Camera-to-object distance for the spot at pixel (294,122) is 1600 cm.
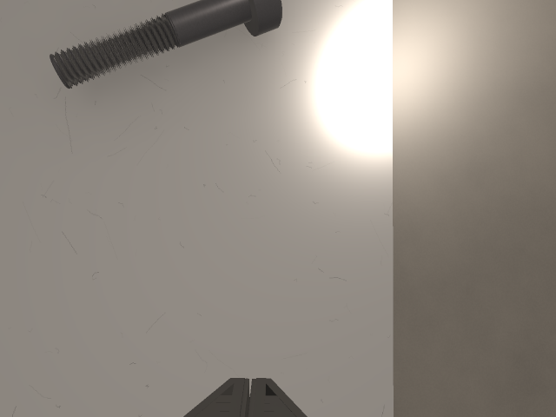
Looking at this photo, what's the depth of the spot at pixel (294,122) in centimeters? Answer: I think there's been a mix-up: it looks like 20.8 cm, not 1600 cm.
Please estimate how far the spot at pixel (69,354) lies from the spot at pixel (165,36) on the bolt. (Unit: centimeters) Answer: about 14.6 cm
